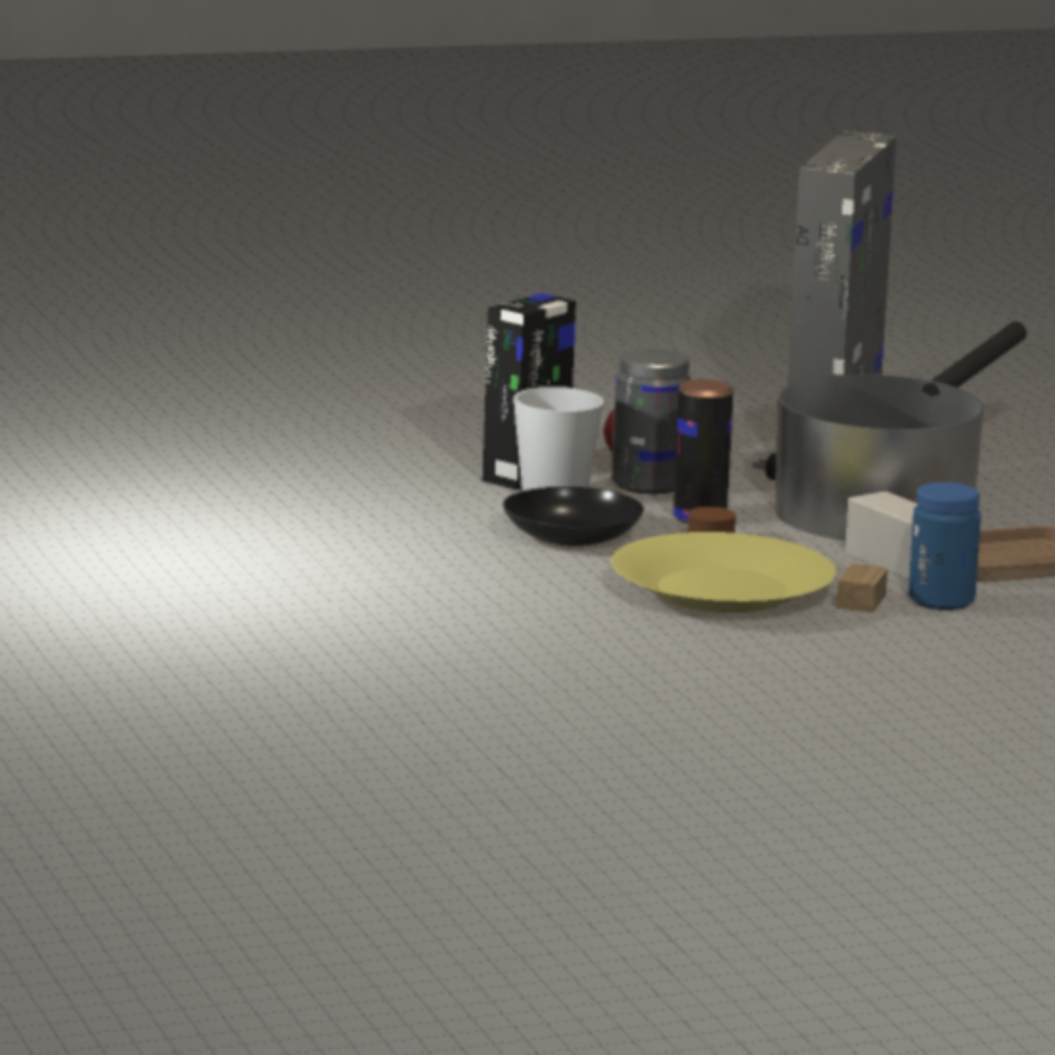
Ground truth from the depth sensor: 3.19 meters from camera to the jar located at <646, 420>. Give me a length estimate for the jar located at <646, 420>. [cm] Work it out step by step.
Depth = 319.0 cm, as given
Opposite edges: (647, 493), (654, 350)
Size in pixels = √((654 - 647)² + (493 - 350)²) = 143 px
Focal length ≈ 4530 px
True size = depth · size in pixels / focal length = 319.0 · 143 / 4530 = 10.1 cm
